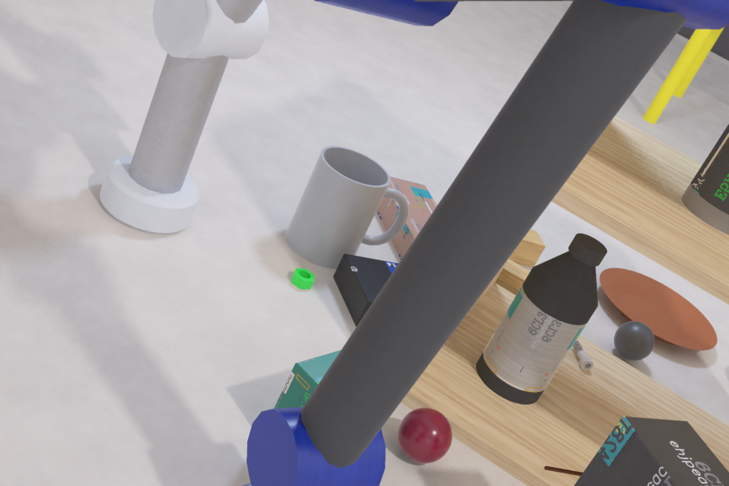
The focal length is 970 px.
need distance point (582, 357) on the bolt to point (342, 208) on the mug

It comes to 286 mm.

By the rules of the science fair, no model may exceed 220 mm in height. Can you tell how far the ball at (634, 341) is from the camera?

1026 mm or so.

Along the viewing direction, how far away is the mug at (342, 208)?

That's 921 mm.

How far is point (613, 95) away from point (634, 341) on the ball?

My estimate is 669 mm.

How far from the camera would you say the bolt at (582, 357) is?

About 968 mm.

